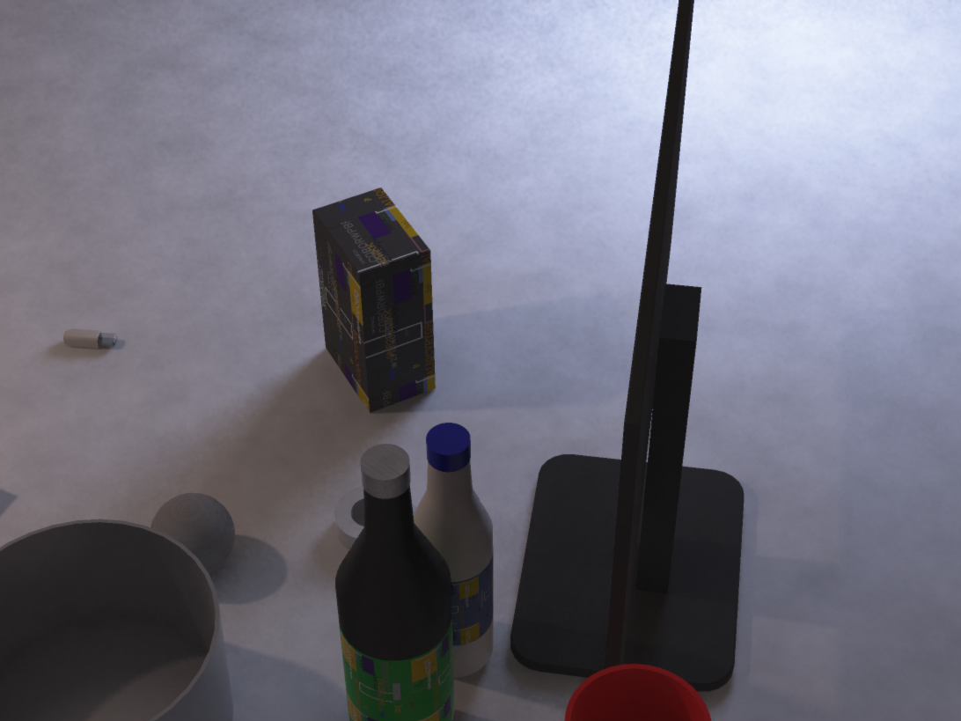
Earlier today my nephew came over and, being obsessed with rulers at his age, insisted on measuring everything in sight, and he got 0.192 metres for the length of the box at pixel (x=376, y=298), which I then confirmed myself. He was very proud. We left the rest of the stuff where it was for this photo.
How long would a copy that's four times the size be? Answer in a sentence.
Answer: That would be 0.768 metres.
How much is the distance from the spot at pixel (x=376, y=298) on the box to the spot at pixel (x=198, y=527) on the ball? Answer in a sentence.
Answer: I get 0.246 metres.
